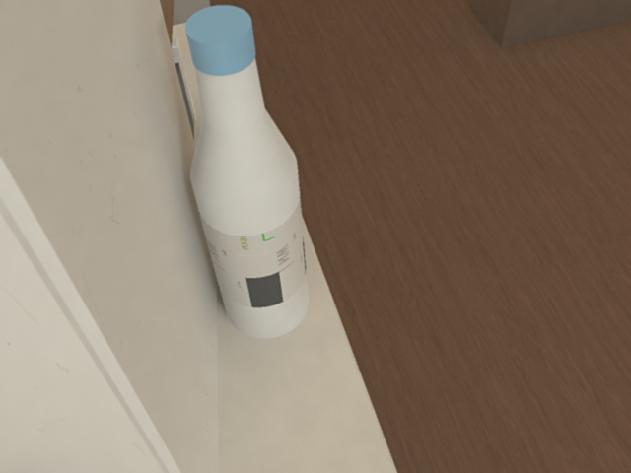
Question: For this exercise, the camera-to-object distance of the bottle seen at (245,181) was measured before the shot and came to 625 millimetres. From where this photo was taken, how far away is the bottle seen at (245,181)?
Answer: 625 millimetres.

